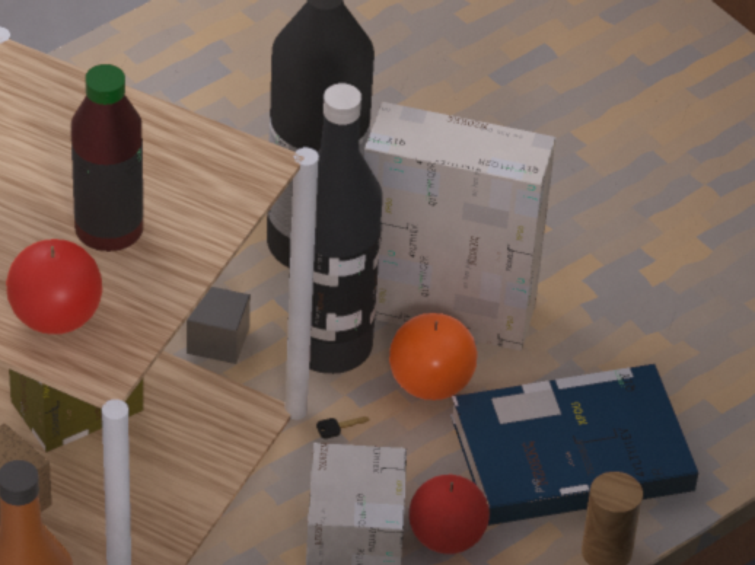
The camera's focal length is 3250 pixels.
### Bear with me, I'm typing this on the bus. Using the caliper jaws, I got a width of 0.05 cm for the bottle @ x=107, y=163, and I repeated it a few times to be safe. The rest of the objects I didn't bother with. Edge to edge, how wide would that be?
0.05 cm can't be right. It looks like about 0.05 m.

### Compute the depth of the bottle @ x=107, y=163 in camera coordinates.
About 2.45 m.

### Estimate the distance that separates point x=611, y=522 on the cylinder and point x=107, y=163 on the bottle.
About 0.54 m.

